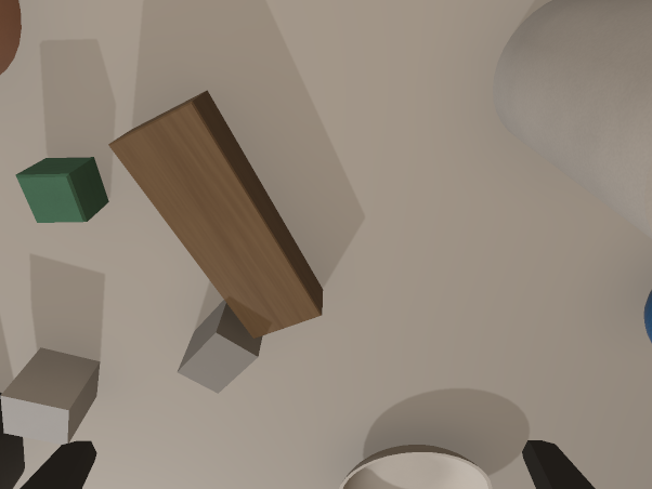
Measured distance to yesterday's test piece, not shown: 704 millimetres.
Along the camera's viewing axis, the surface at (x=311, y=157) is 209 millimetres out.
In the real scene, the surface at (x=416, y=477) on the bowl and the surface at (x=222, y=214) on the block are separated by 298 millimetres, point to point.
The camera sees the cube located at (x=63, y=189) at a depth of 193 millimetres.
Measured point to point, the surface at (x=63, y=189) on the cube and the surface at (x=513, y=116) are 208 millimetres apart.
